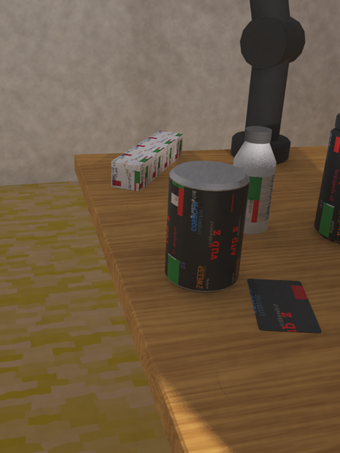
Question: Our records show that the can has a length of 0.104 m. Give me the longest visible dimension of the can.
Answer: It's 0.104 m long.

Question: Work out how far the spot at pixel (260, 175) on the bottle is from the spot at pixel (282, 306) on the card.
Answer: Straight line: 0.142 m.

